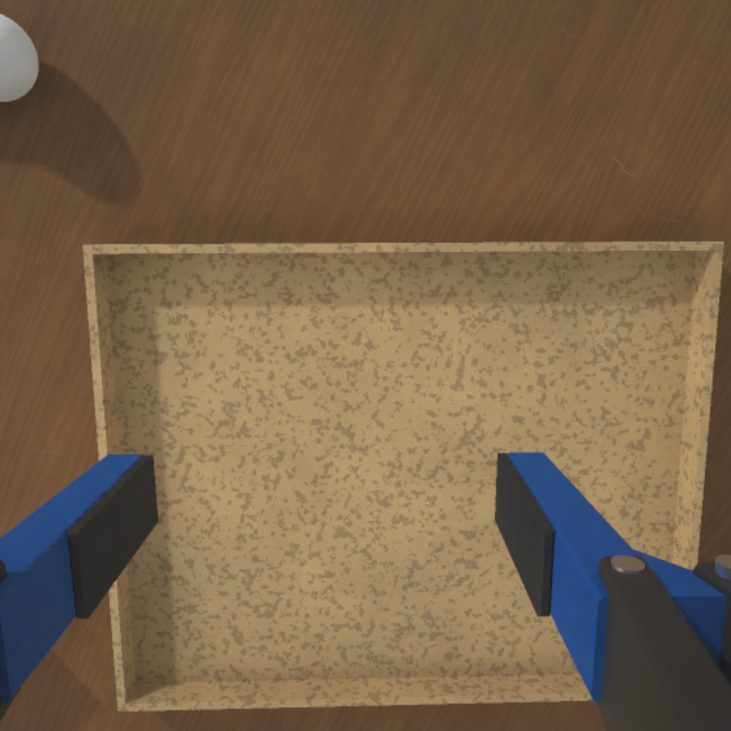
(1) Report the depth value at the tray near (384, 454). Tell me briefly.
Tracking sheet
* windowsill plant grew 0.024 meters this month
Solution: Looks like 0.26 meters.
